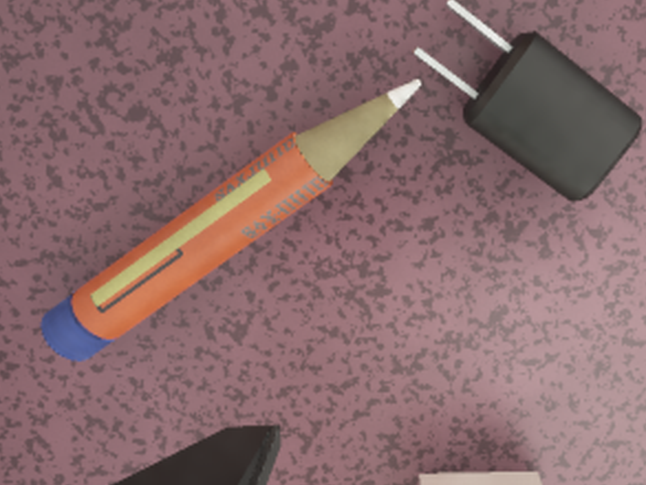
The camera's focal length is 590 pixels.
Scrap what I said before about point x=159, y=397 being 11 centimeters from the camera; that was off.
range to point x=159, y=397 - 18 centimeters
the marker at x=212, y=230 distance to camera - 14.6 centimeters
